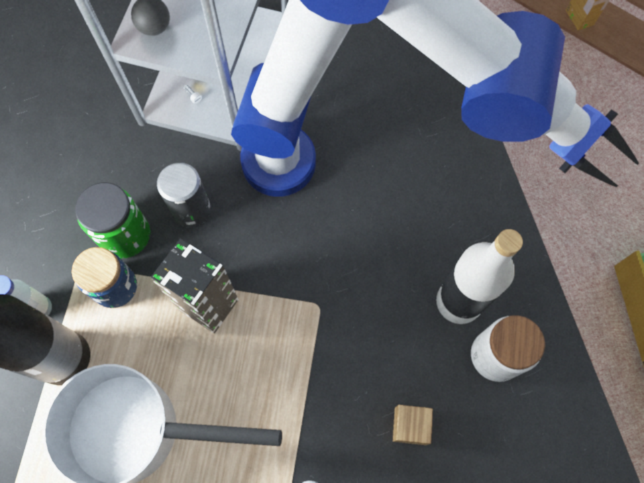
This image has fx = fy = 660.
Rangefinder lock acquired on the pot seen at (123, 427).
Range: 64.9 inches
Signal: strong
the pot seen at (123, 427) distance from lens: 64.9 inches.
